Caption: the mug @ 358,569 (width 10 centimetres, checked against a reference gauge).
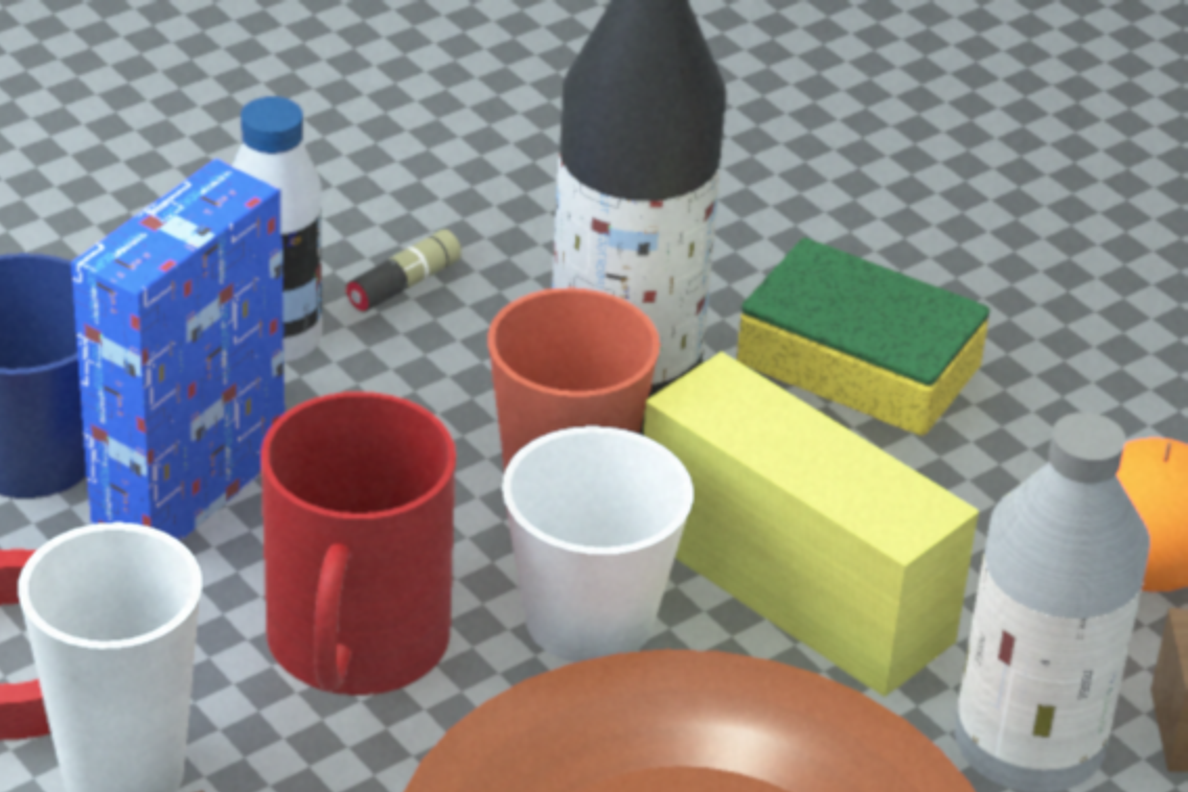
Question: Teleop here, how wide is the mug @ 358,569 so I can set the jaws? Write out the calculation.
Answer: True size ≈ 10.0 cm (your figure)
There's nothing to calculate: the width is 10.0 cm.
